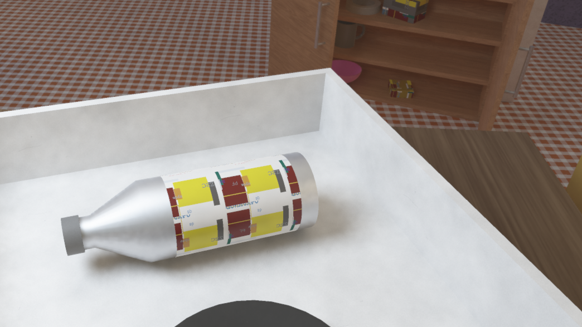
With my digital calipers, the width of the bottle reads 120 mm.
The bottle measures 120 mm across.
